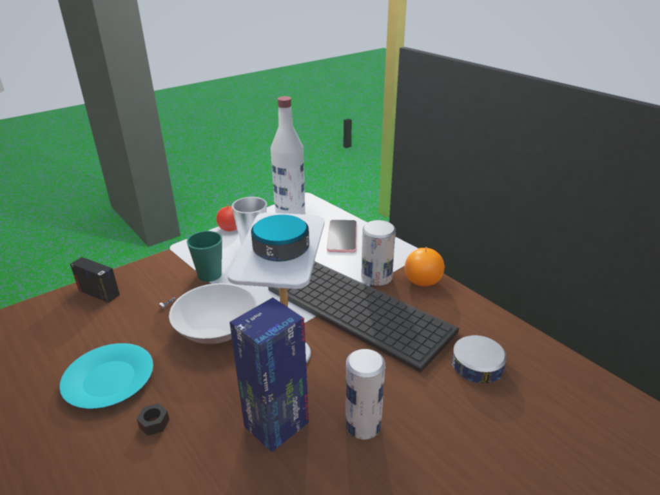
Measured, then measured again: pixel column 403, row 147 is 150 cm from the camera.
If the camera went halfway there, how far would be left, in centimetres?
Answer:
75 centimeters
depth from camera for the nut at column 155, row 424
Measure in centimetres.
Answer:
around 75.9 centimeters
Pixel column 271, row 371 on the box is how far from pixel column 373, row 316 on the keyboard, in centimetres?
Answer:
around 33.1 centimeters
